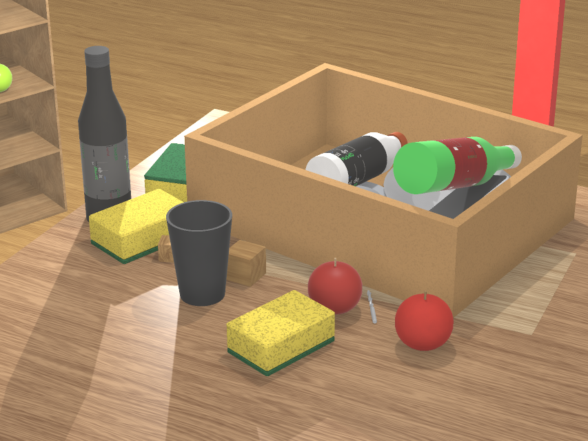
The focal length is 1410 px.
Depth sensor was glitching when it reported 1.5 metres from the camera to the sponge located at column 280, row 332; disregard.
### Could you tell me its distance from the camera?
About 1.52 metres.

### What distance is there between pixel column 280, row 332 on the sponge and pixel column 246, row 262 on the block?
About 0.17 metres.

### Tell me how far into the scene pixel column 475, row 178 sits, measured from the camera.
About 1.69 metres.

